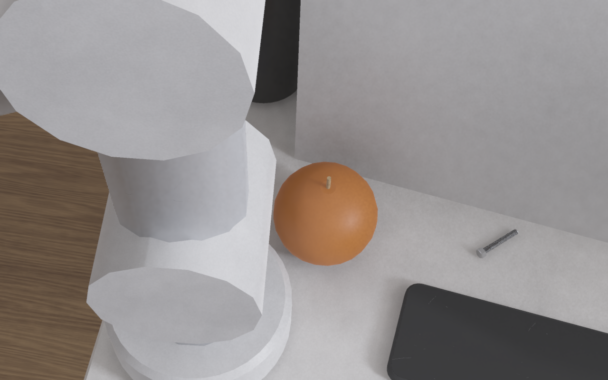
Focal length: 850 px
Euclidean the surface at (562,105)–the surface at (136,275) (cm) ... 25.7
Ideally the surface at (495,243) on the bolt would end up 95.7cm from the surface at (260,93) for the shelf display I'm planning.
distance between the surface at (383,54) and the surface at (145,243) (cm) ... 18.8
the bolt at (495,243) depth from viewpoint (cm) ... 56.8
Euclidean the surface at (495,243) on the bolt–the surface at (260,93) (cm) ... 19.7
